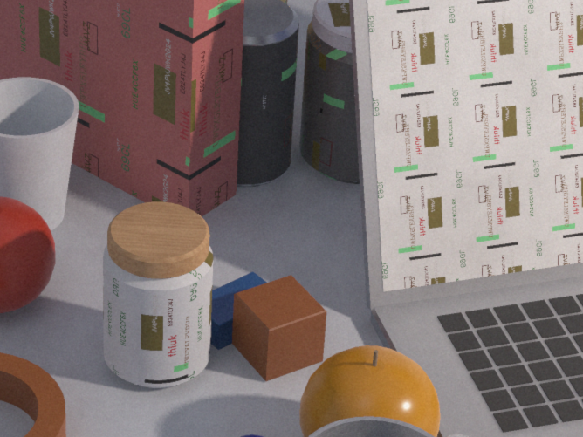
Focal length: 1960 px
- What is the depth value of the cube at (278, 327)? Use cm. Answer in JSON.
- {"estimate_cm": 118.4}
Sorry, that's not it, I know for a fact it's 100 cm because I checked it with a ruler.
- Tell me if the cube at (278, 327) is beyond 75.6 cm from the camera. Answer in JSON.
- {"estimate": true}
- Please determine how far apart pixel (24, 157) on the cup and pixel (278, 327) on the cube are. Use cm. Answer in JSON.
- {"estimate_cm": 17.9}
